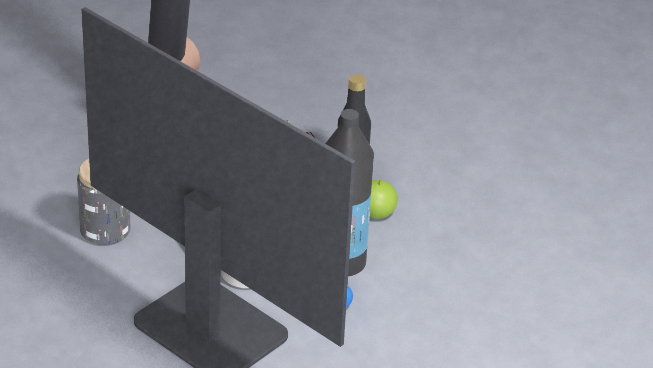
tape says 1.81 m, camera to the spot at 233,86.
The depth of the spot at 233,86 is 1.81 m.
